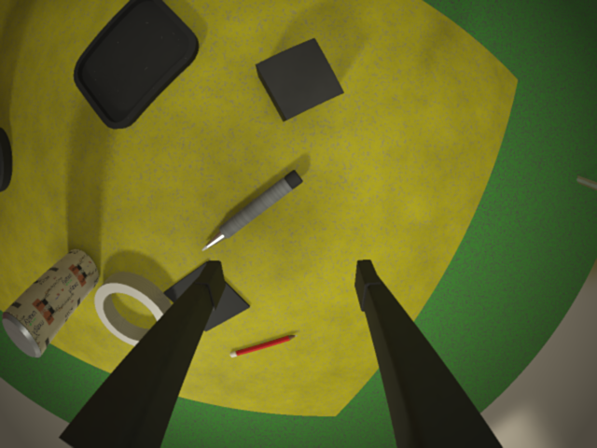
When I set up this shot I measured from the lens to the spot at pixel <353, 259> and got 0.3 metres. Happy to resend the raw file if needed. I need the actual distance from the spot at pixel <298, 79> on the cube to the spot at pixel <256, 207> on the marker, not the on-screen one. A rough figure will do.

0.13 metres

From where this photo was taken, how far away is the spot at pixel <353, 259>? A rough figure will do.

0.3 metres

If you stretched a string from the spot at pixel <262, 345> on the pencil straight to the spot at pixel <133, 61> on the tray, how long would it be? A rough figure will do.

0.38 metres

